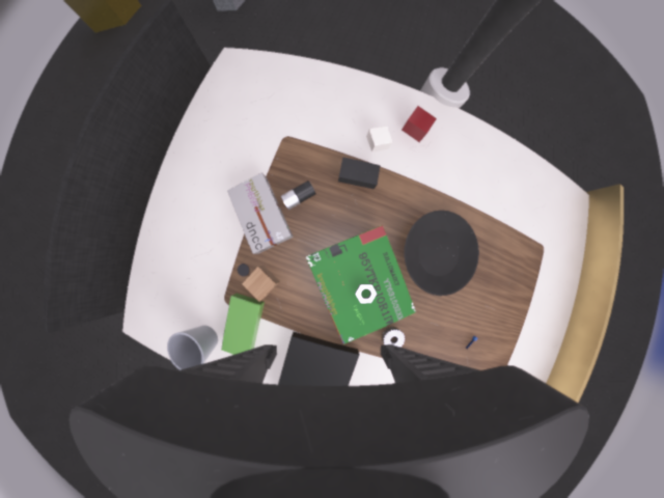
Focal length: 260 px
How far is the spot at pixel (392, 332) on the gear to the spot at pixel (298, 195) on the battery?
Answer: Straight line: 26.2 centimetres.
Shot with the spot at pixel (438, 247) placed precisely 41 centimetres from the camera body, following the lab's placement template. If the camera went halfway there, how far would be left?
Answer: Going by the figure you gave, it's 20.5 centimetres.
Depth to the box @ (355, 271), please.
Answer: That's 37.6 centimetres.
